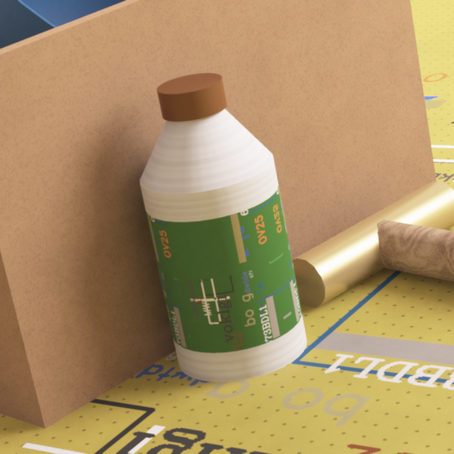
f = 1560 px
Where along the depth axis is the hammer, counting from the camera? 780 mm
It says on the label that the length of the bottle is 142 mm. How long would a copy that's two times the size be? 284 mm
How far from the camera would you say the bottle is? 697 mm
